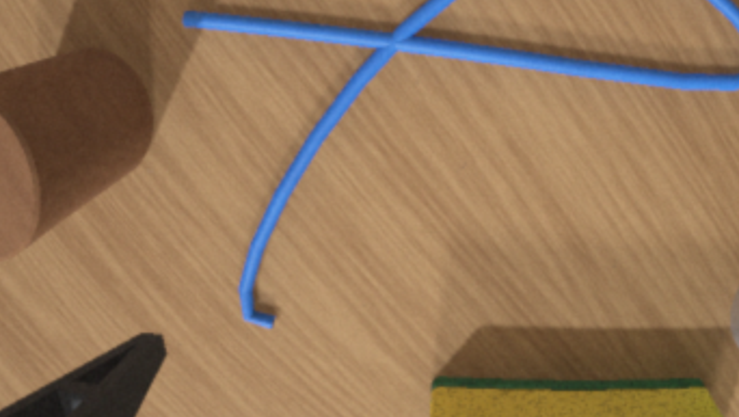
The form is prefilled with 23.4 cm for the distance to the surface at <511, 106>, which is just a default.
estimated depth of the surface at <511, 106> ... 20 cm.
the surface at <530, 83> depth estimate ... 19.6 cm.
